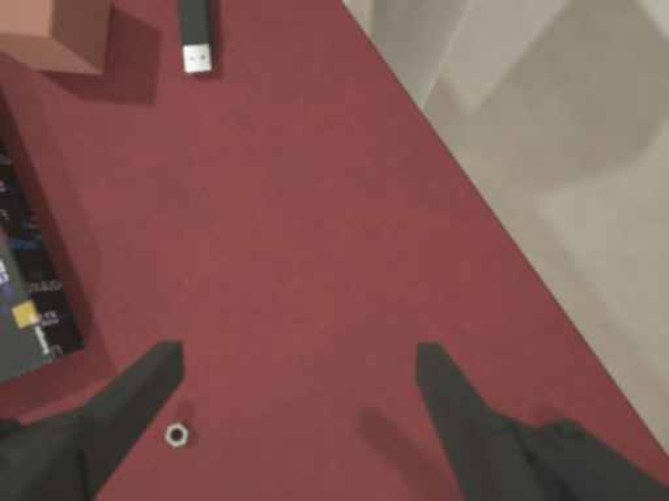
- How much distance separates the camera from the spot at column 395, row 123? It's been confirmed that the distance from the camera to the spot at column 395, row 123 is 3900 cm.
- I think there's been a mix-up: it looks like 19 cm, not 3900 cm.
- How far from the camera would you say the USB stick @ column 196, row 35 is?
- 19 cm
